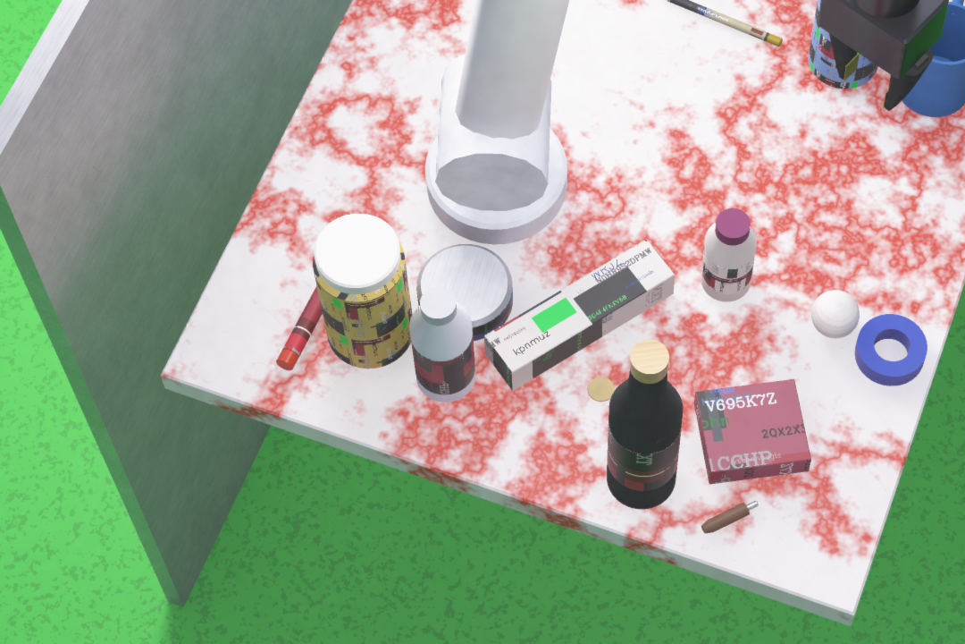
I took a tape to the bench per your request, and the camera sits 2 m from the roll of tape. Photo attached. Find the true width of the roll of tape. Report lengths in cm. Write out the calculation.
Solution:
Depth ≈ 200.0 cm (given)
Opposite edges: (857, 341), (924, 358)
Size in pixels = sqrt((924 - 857)^2 + (358 - 341)^2) = 69 px
Focal length ≈ 2240 px
Physical size = depth * size in pixels / focal length = 200.0 * 69 / 2240 = 6.2 cm
